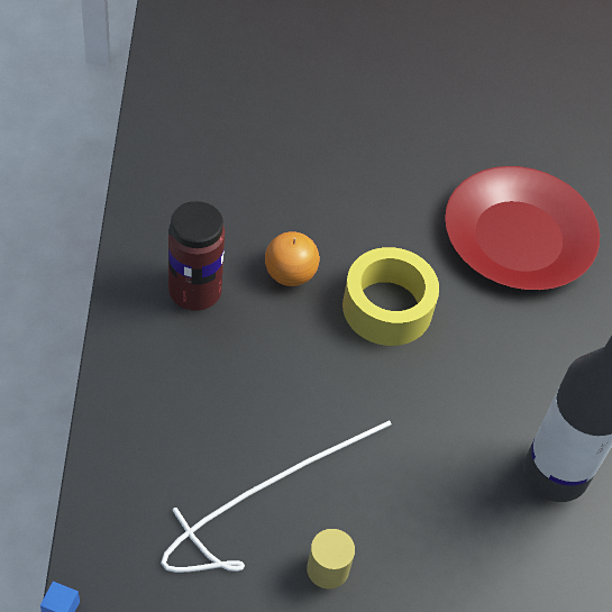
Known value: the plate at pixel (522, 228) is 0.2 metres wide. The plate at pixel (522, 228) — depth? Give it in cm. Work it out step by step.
True size = 20.0 cm (given)
Opposite edges: (448, 203), (597, 252)
Size in the image = sqrt((597 - 448)**2 + (252 - 203)**2) = 157 px
Focal length ~ 1290 px
Depth = focal length * true size / size in the image = 1290 * 20.0 / 157 = 164.3 cm
